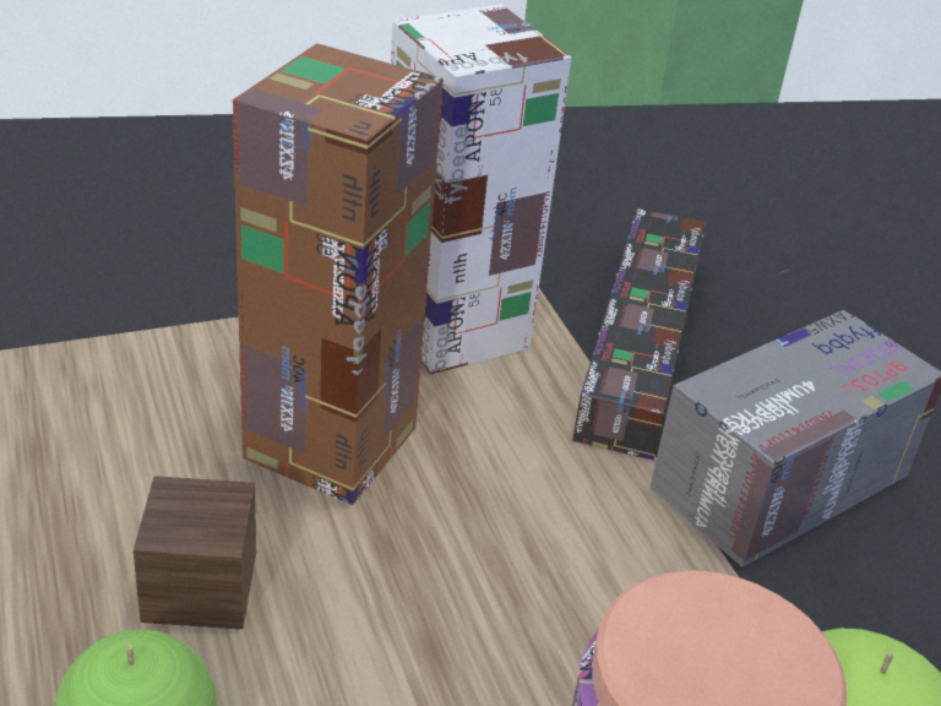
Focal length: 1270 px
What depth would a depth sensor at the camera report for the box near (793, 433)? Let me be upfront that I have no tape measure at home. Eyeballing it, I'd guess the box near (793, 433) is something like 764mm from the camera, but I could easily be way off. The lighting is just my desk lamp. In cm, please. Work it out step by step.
Real span ~ 15.3 cm
Endpoints: (665, 500), (919, 358)
Span in the image = sqrt((919 - 665)**2 + (500 - 358)**2) = 291 px
Distance from the camera = focal length * real span / span in the image = 1270 * 15.3 / 291 = 66.8 cm
